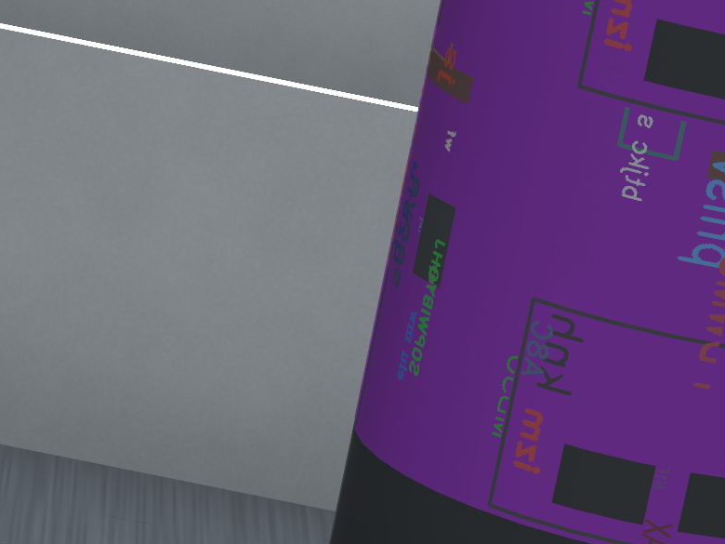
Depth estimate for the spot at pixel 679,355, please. 60.4 centimeters.
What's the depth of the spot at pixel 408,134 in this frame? 73.3 centimeters.
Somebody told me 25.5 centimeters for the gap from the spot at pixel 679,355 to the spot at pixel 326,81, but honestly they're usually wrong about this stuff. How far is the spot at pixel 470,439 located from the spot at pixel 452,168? Around 4.1 centimeters.
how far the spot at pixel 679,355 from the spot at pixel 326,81 That's roughly 53.5 centimeters.
